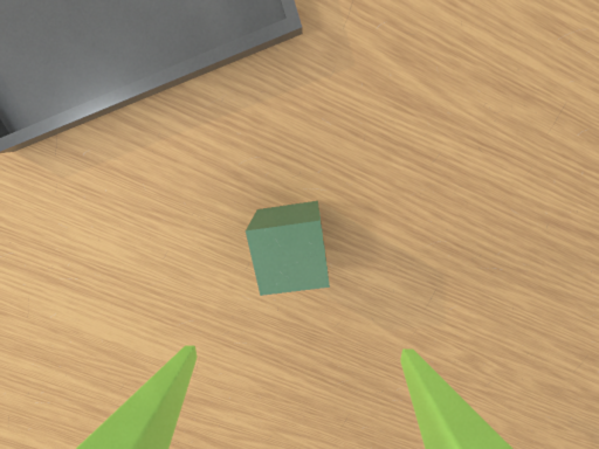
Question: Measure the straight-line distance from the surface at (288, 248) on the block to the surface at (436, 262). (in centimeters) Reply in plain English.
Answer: ~14 cm

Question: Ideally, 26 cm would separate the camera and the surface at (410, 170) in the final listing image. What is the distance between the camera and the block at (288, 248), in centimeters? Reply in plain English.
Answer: It's about 21 cm away.

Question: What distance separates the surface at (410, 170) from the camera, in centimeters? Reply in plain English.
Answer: 24.1 cm.

